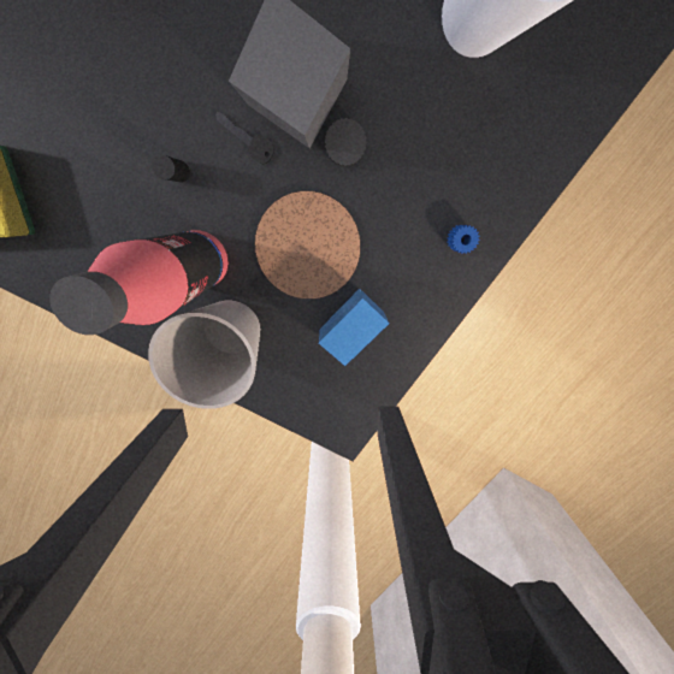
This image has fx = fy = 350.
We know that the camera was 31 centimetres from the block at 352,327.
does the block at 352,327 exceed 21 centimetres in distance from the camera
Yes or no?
Yes
